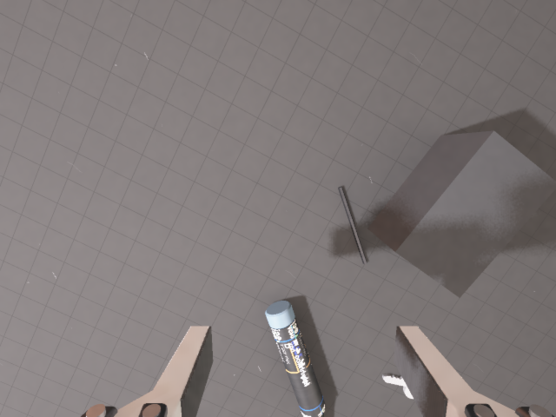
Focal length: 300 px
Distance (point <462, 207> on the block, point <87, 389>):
28.4 centimeters.
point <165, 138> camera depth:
19.3 centimeters.
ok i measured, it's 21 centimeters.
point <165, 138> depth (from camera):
21 centimeters.
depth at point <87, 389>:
24.7 centimeters.
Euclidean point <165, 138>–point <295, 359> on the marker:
18.4 centimeters.
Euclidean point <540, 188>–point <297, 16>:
17.7 centimeters.
